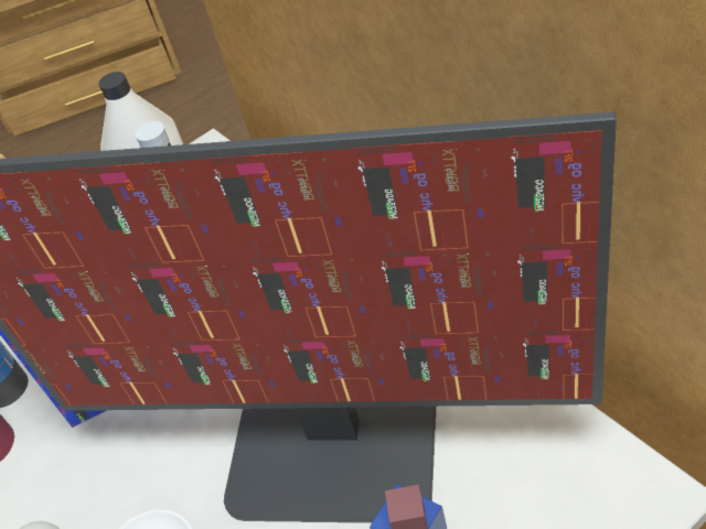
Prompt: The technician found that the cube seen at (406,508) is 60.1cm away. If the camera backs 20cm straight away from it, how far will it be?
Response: 80.1cm

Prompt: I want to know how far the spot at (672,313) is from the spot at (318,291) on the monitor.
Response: 30cm

